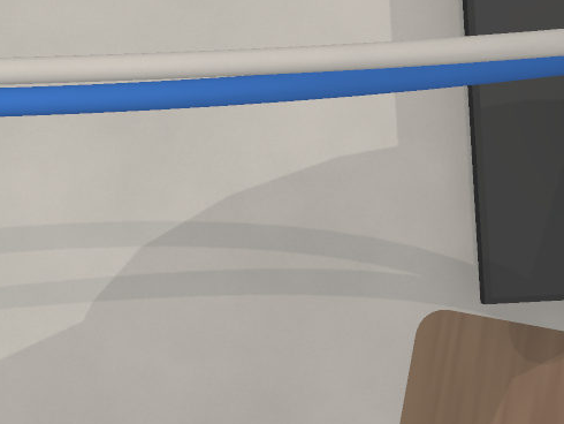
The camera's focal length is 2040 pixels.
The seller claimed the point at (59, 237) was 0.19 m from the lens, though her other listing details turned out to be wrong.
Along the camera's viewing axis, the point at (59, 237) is 0.667 m out.
